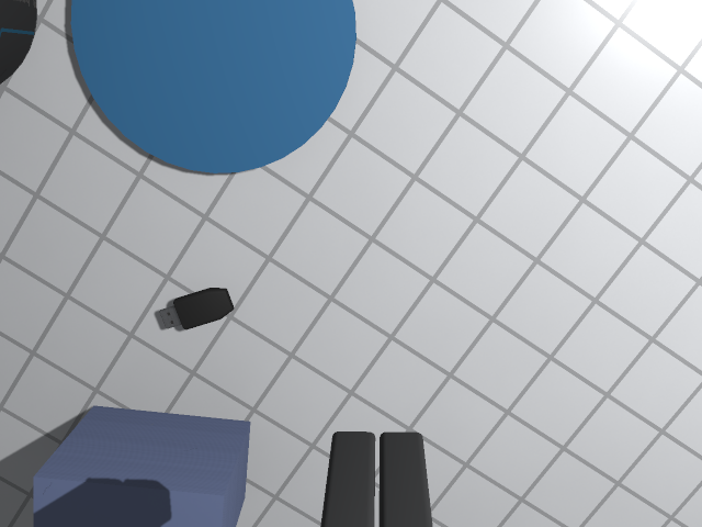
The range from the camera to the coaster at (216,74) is 10.9 inches.
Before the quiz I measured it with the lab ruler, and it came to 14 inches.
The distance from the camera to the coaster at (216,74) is 14 inches.
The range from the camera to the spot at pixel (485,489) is 16.2 inches.
